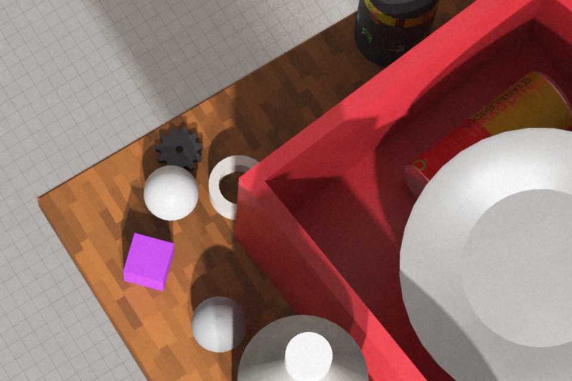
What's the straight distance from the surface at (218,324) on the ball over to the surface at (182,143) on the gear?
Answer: 0.16 meters
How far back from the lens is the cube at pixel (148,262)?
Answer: 1.83 meters
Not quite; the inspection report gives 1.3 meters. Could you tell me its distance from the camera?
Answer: 1.3 meters
